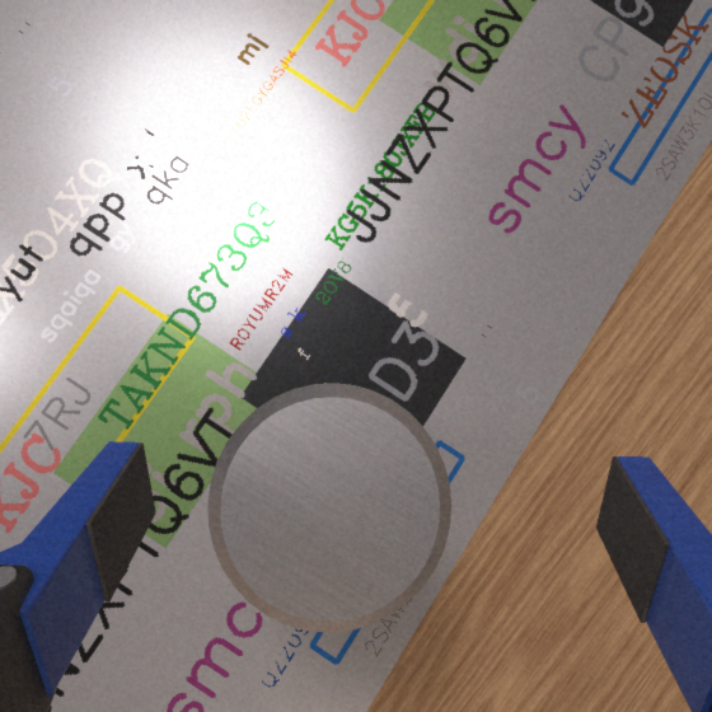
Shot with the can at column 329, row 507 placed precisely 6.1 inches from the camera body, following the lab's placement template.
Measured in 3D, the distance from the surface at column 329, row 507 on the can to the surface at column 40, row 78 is 10.7 inches.
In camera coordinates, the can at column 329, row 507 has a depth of 6.1 inches.
